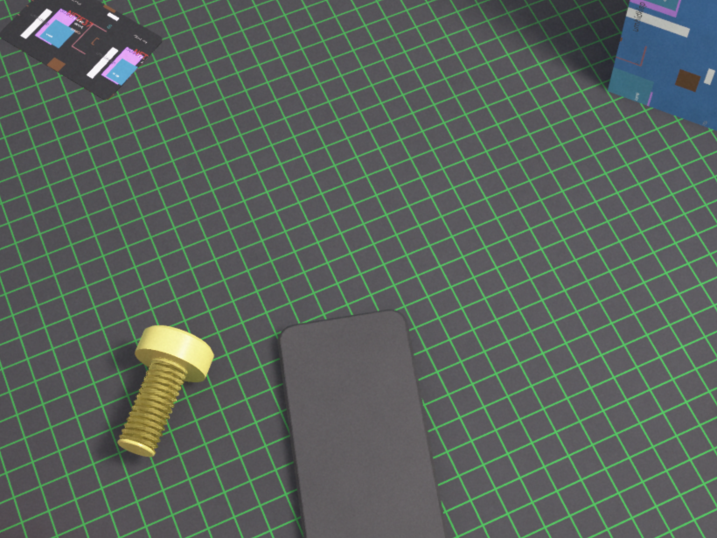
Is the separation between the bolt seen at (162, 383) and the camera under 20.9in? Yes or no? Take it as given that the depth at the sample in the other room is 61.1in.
no
